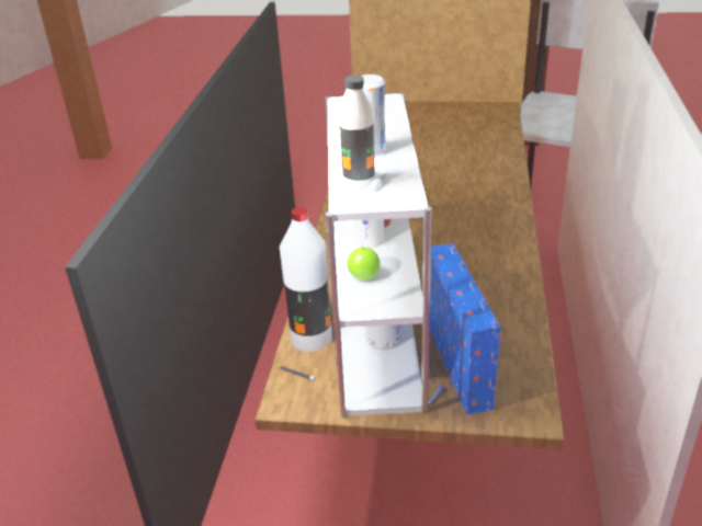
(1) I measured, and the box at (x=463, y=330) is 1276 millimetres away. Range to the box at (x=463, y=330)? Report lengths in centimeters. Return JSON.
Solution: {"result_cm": 127.6}
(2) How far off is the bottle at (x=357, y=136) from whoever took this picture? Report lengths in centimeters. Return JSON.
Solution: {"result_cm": 112}
